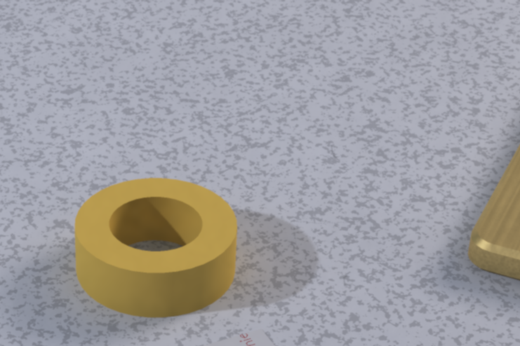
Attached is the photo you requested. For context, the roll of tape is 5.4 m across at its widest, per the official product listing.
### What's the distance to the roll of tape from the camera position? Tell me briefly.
About 50.1 centimetres from the camera.

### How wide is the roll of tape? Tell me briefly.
That 5.4 m doesn't fit this picture. I'd estimate 5.4 centimetres.

